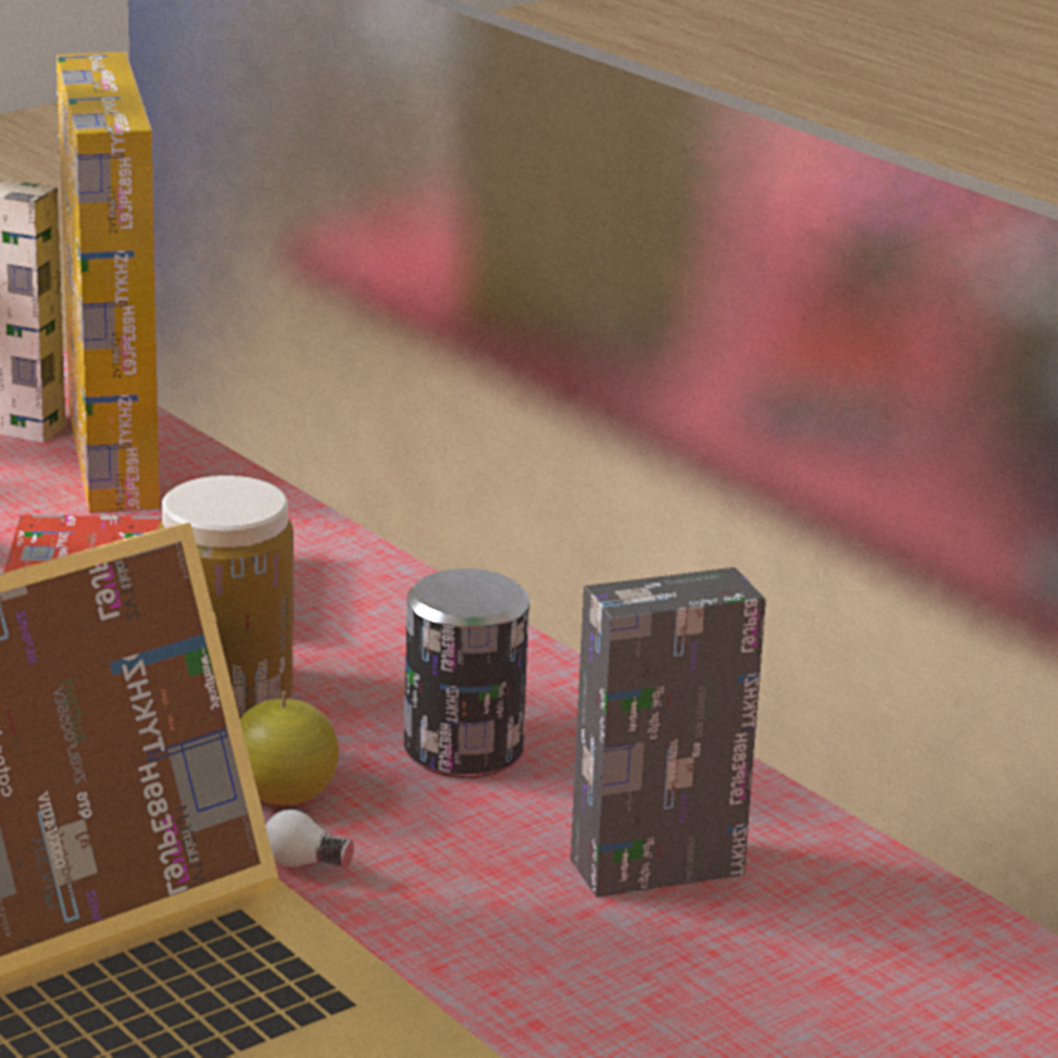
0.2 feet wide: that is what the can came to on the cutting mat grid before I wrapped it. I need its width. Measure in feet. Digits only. 0.2
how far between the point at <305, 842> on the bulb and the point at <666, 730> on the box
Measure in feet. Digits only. 0.6
